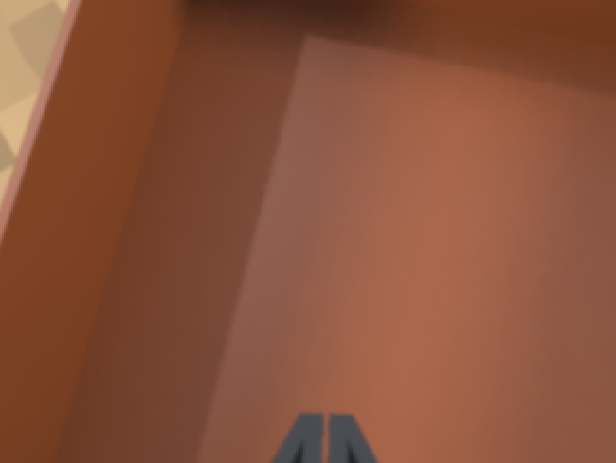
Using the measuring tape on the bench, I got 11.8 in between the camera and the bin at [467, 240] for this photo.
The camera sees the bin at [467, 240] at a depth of 11.8 in.
